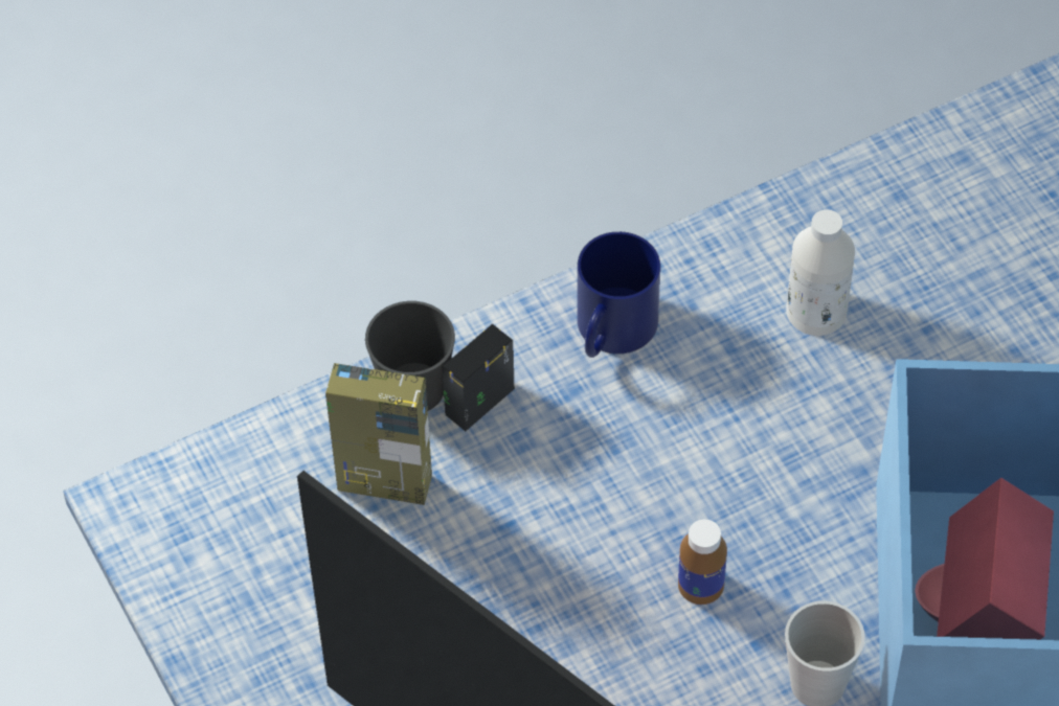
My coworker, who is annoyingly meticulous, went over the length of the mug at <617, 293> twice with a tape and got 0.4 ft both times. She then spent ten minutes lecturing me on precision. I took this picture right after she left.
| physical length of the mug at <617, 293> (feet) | 0.4 |
